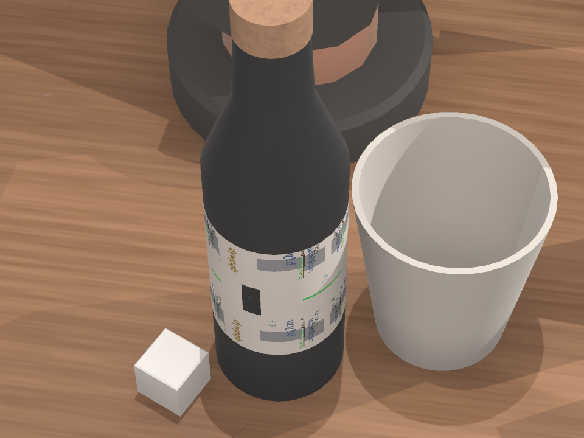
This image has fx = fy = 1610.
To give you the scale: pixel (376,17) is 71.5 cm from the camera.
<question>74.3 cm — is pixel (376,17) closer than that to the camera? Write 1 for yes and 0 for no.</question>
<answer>1</answer>
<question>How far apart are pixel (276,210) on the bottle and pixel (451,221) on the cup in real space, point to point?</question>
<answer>It comes to 13.8 cm.</answer>
